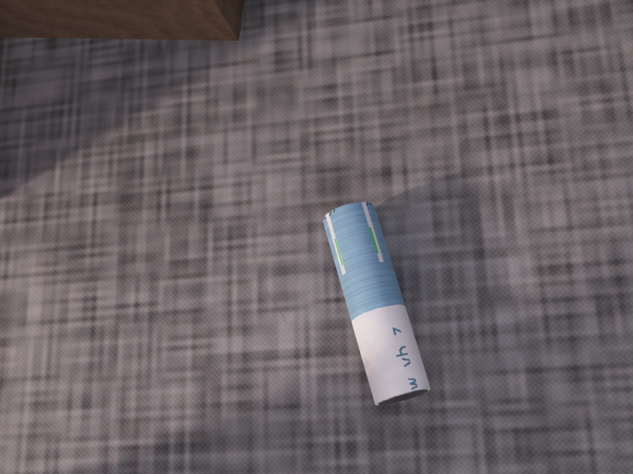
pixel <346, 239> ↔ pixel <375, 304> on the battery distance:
2.4 cm
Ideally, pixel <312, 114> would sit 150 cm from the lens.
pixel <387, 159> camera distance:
28.4 cm
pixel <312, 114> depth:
29.6 cm
